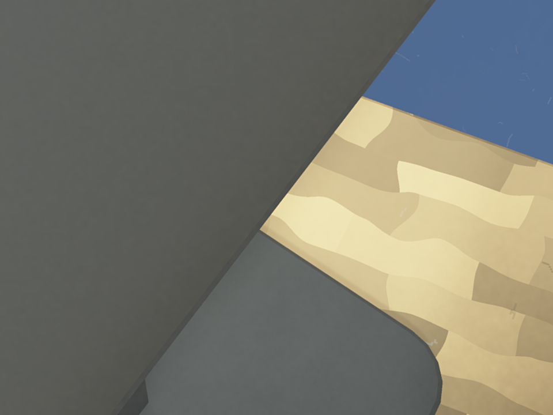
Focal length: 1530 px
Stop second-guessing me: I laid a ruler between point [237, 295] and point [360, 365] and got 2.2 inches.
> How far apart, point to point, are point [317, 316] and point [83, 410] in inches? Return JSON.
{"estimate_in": 6.3}
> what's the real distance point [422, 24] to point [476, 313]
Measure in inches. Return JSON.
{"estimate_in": 32.7}
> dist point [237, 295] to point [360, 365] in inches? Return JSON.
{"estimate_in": 2.2}
